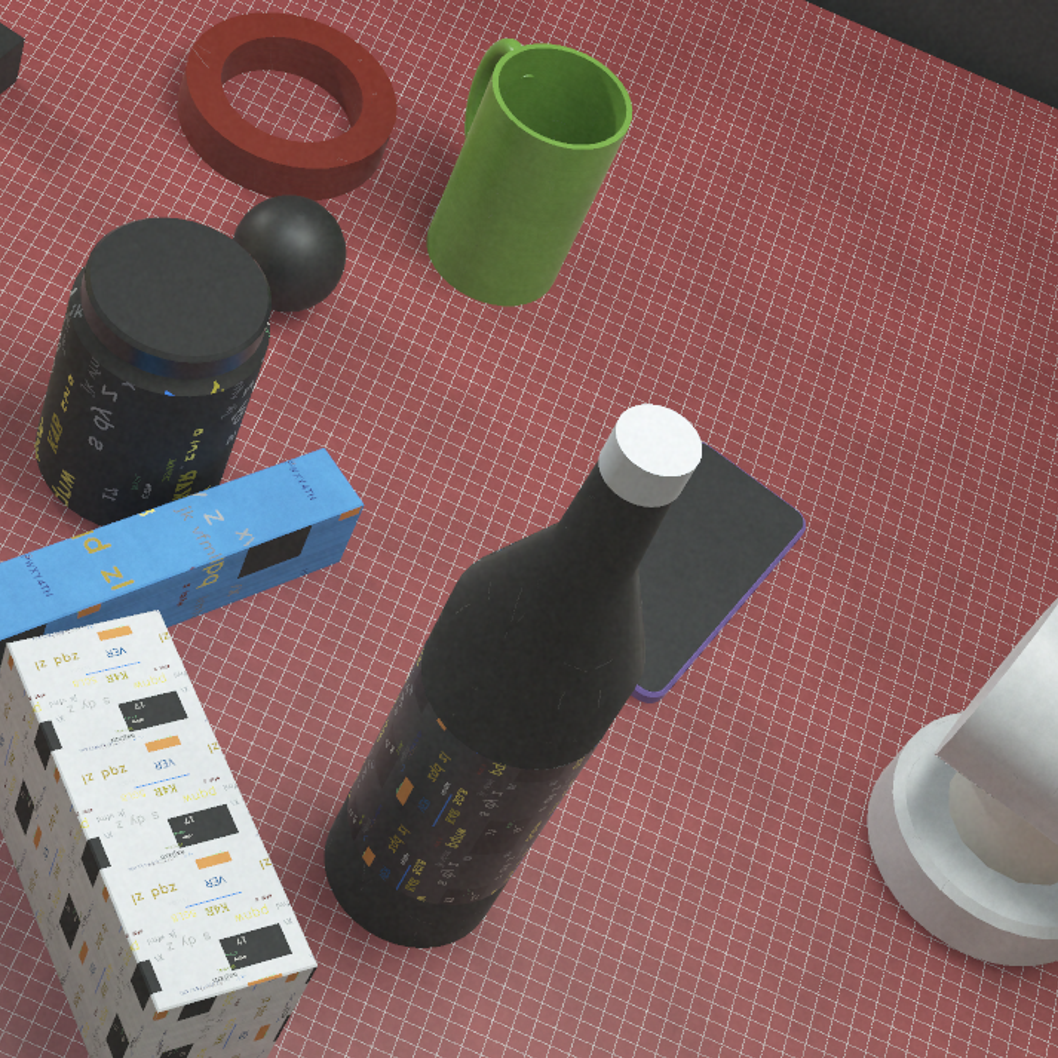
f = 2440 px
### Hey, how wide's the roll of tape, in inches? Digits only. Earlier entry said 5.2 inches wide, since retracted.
4.3

